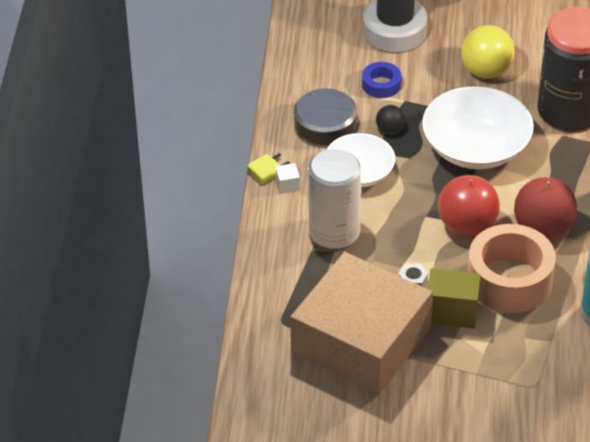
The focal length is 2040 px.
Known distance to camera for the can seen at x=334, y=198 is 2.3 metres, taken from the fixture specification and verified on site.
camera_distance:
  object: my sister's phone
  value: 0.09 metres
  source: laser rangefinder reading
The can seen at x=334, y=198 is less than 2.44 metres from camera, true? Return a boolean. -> true
